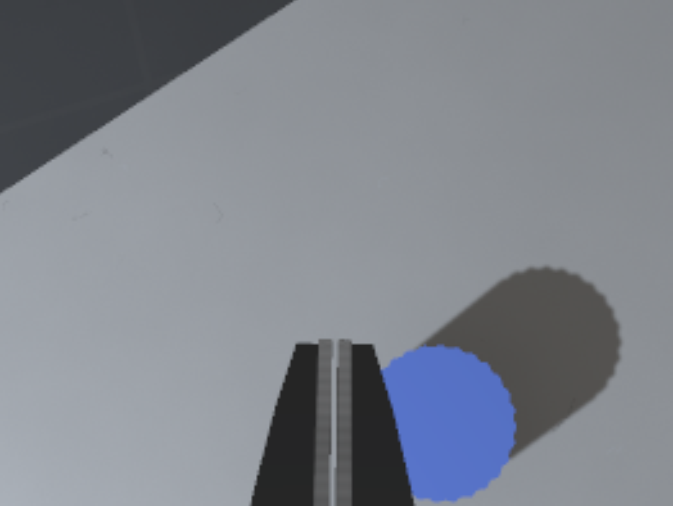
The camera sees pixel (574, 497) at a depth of 0.22m.
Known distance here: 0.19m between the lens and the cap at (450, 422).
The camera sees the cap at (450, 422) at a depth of 0.19m.
